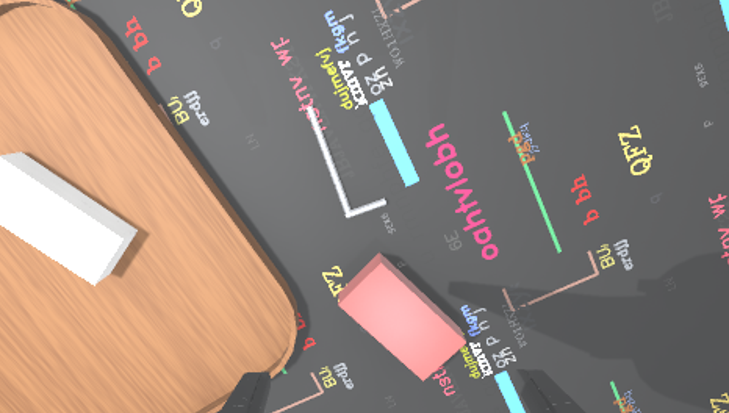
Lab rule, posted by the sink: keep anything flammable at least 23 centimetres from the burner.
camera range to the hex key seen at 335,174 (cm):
25.4
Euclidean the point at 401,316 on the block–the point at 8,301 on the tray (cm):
19.6
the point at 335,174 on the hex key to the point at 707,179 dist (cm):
17.1
